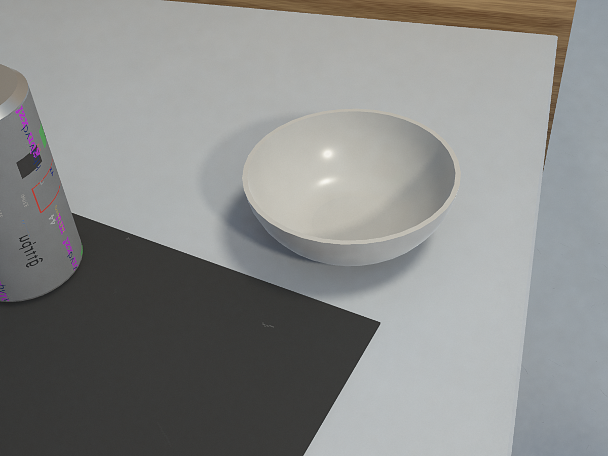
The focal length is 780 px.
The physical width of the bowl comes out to 12.1 centimetres.
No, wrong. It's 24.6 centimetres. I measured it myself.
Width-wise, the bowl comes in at 24.6 centimetres.
